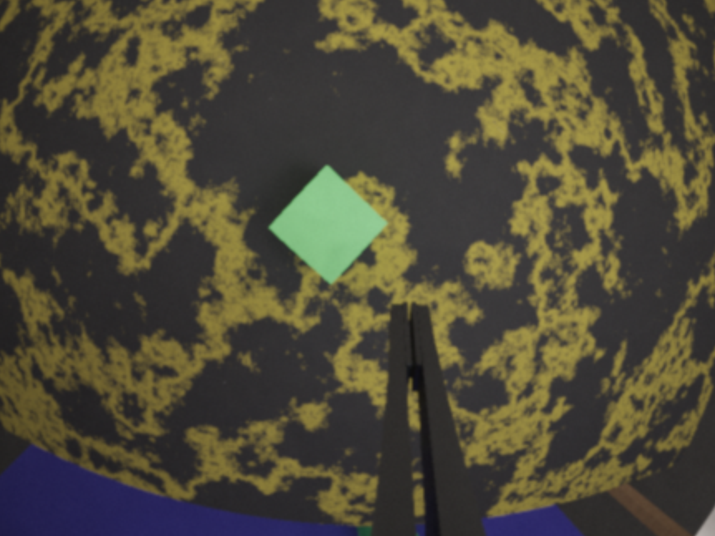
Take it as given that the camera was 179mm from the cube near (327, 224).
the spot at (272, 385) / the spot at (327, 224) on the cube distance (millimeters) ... 121
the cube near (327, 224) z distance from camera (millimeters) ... 179
